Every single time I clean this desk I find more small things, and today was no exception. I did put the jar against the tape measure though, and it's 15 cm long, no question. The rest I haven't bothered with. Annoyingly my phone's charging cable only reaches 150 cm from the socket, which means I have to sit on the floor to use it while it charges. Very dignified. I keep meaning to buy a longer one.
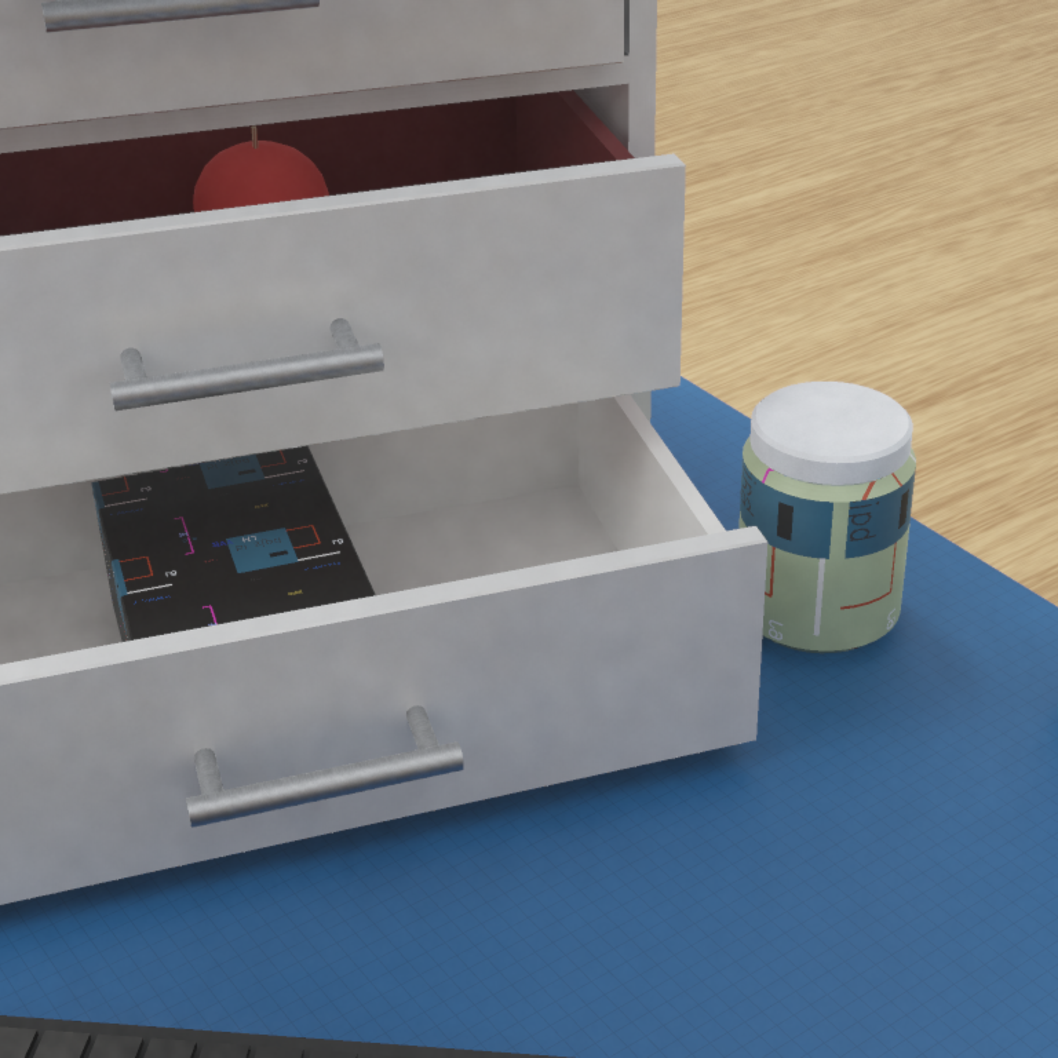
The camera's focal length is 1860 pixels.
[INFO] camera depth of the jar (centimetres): 98
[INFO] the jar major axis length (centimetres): 15
